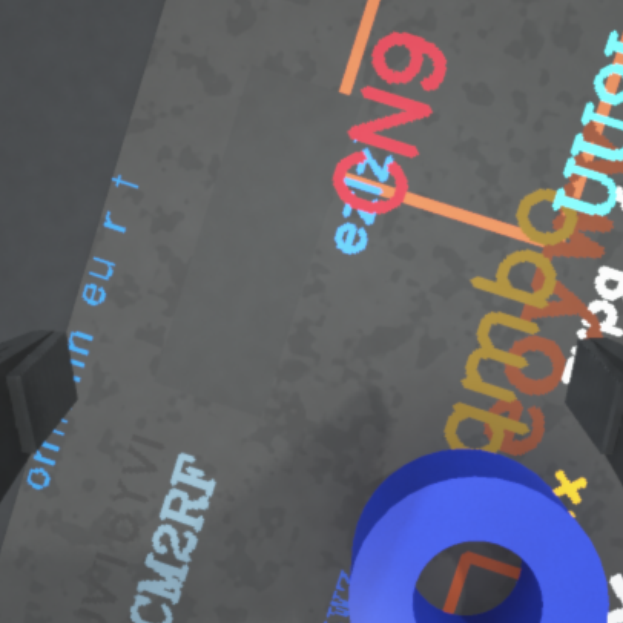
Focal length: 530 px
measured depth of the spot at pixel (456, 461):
14 cm
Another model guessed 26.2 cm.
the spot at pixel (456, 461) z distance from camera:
14 cm
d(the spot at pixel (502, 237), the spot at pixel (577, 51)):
5.4 cm
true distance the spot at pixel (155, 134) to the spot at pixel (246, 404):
8.1 cm
